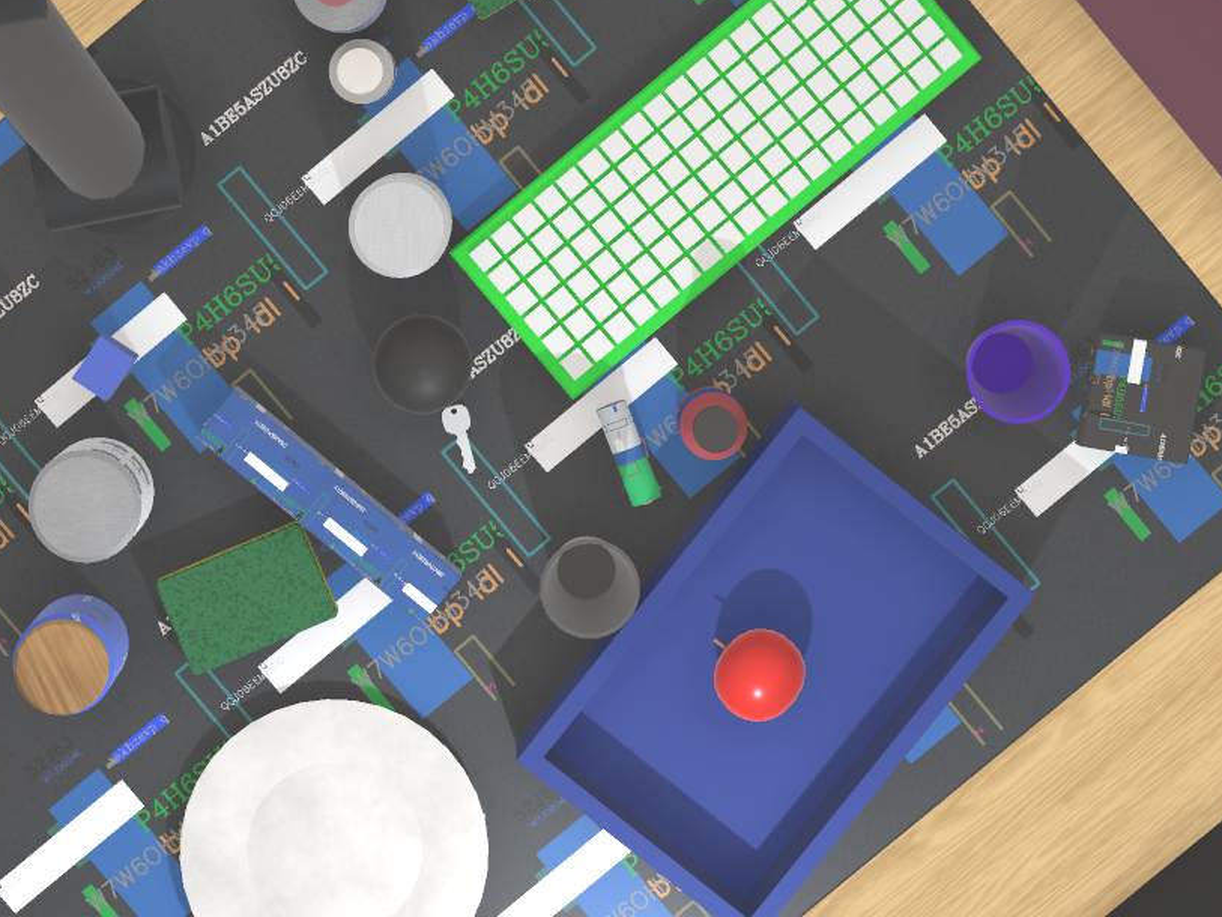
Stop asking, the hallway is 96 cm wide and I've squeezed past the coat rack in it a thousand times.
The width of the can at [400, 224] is 7 cm.
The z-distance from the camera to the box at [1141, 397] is 285 cm.
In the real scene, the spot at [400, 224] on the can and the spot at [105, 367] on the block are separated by 24 cm, point to point.
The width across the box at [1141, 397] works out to 8 cm.
